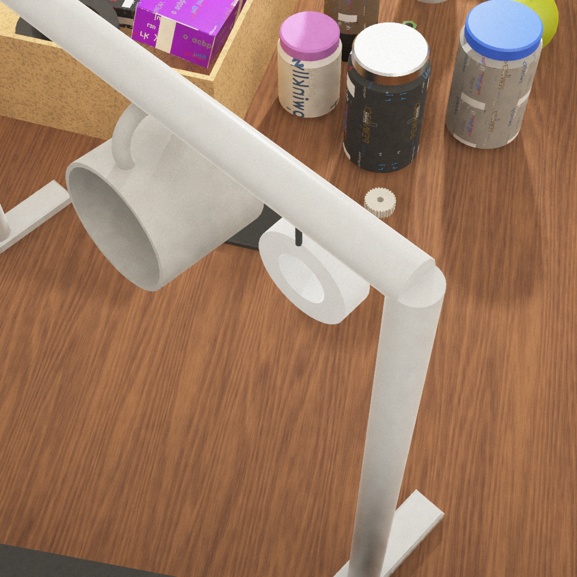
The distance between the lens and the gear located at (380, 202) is 95cm.
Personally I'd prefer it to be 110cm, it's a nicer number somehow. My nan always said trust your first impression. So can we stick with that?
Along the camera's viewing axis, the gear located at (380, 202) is 95cm out.
